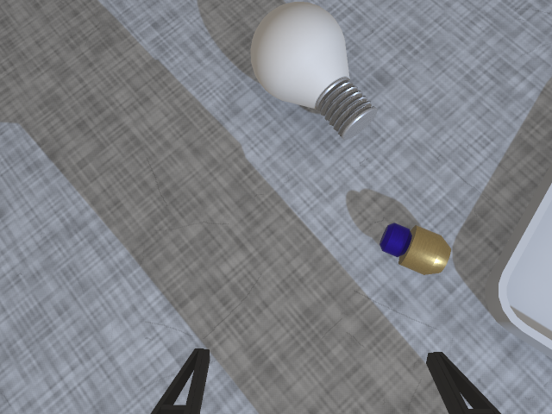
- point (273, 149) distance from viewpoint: 27 centimetres
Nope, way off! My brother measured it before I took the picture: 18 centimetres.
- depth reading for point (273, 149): 18 centimetres
